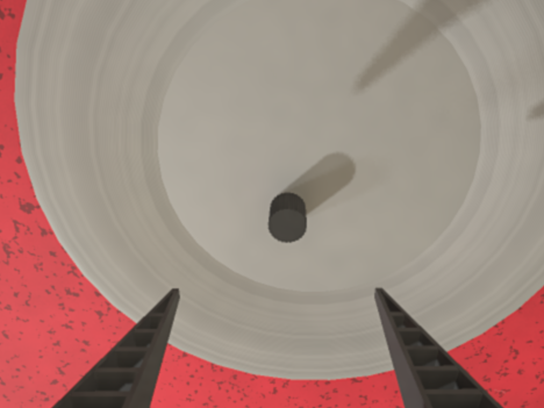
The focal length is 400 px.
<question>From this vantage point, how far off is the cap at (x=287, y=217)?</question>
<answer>18 cm</answer>
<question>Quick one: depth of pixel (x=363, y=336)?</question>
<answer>22.2 cm</answer>
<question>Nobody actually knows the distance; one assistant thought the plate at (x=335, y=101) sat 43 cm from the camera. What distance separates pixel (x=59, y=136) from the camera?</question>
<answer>17.6 cm</answer>
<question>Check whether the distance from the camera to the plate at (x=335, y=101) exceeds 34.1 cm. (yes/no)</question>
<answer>No</answer>
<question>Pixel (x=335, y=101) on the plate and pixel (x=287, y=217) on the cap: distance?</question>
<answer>5.5 cm</answer>
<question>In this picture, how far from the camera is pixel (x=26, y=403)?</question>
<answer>27.8 cm</answer>
